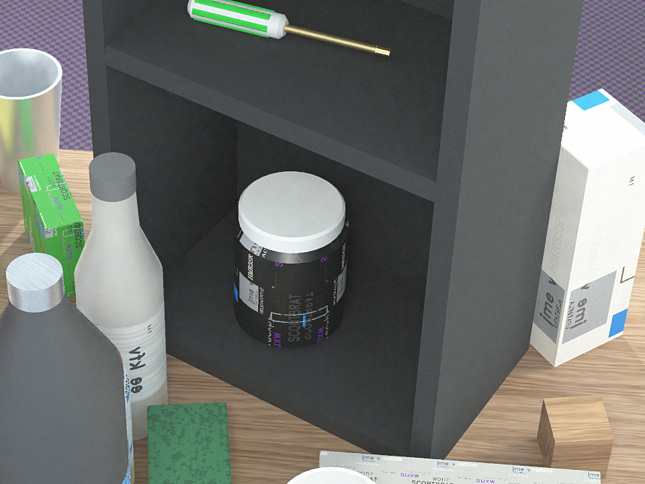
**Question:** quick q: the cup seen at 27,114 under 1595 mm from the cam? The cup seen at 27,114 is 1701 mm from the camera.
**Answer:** no

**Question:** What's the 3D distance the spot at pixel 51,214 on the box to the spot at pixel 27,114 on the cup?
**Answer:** It comes to 132 mm.

